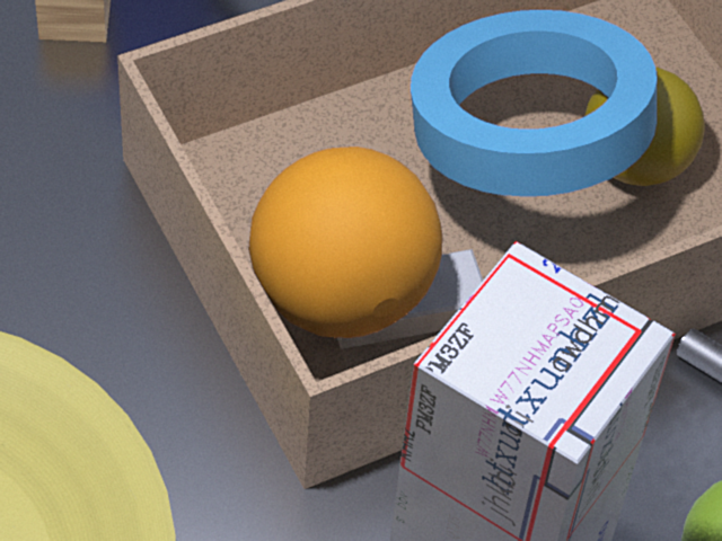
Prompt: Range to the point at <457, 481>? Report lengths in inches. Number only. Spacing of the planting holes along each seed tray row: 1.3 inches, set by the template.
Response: 30.9

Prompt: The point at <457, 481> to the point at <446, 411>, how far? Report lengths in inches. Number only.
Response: 1.6

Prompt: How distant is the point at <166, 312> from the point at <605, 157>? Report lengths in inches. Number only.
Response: 8.3

